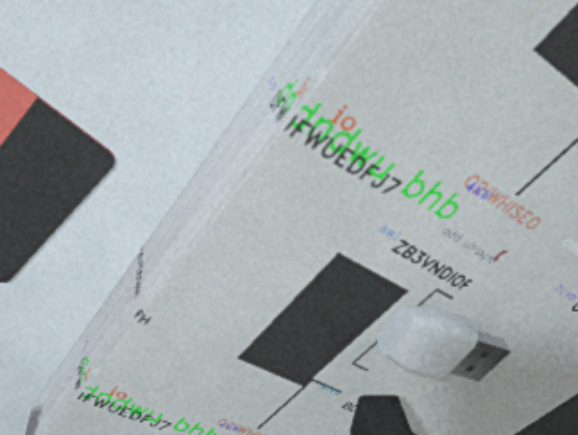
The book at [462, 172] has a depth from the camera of 119 millimeters.
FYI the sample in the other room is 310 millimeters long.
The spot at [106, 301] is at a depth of 153 millimeters.
